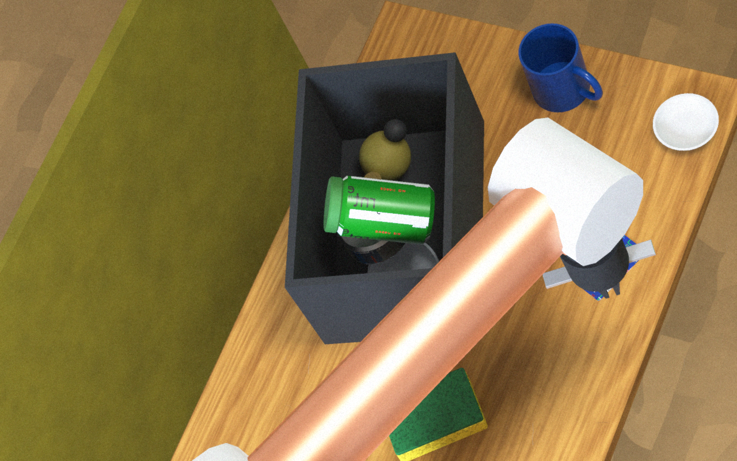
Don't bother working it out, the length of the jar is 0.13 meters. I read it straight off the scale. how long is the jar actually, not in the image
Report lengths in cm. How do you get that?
Actual size = 13.0 cm (your figure)
There's nothing to calculate: the length is 13.0 cm.
